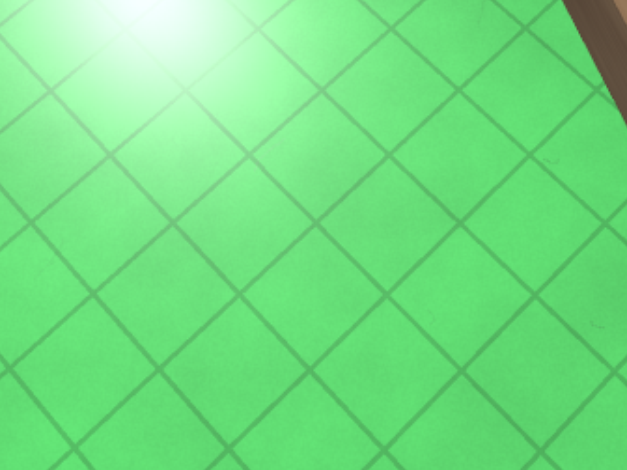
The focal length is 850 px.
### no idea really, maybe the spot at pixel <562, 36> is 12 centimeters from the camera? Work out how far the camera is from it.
22.1 centimeters

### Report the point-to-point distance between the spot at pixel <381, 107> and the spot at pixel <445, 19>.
3.1 centimeters

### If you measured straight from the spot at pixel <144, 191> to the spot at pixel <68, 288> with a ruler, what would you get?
3 centimeters

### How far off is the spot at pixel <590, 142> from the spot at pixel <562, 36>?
3.1 centimeters

